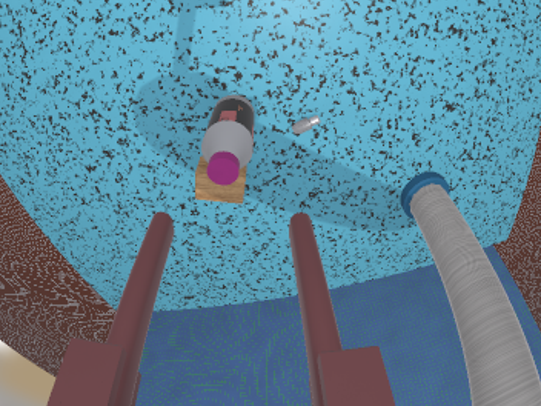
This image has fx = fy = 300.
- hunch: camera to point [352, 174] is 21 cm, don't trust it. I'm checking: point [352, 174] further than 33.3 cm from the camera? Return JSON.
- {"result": true}
